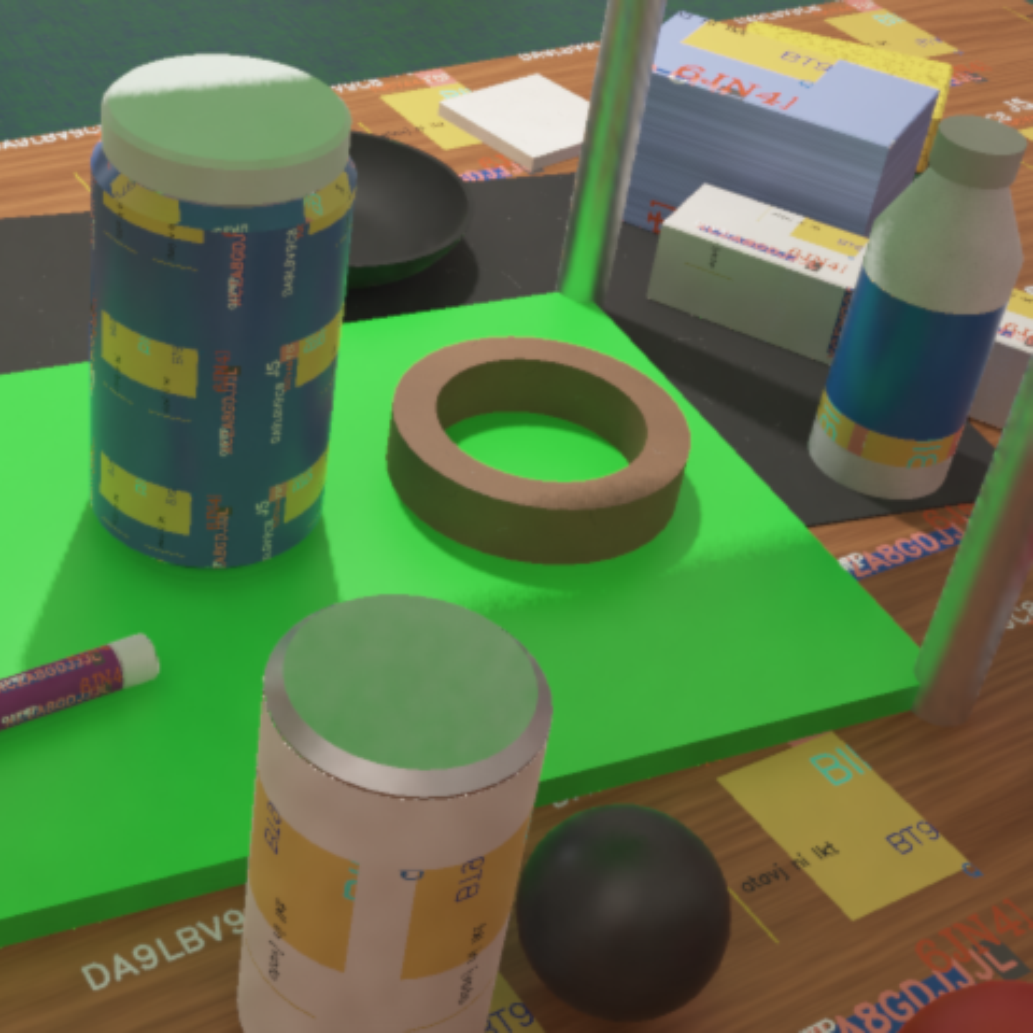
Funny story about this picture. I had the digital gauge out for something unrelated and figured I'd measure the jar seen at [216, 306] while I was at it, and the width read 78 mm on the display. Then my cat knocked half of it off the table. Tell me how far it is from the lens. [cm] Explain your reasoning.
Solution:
Actual size: about 7.8 cm (as stated)
Endpoints: (90, 311), (342, 312)
Size in pixels = sqrt((342 - 90)^2 + (312 - 311)^2) = 252 px
Focal length: about 1840 px
Distance = focal length * actual size / size in pixels = 1840 * 7.8 / 252 = 57.0 cm
